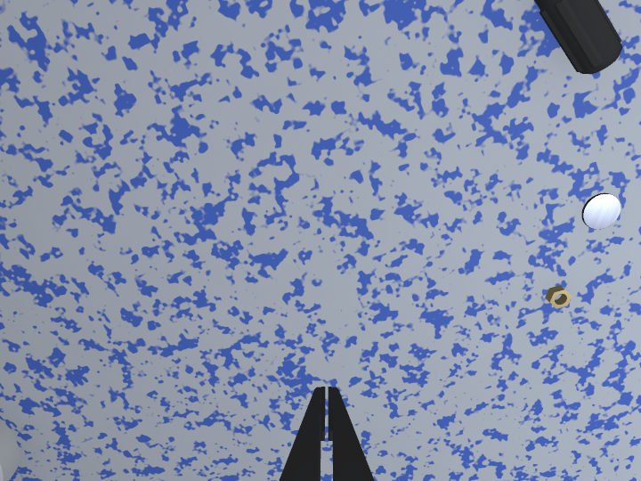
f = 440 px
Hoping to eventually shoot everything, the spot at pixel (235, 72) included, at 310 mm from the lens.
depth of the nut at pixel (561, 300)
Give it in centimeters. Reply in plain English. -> Somewhere near 29.6 centimeters.
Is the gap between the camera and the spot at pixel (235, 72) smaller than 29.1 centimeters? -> yes
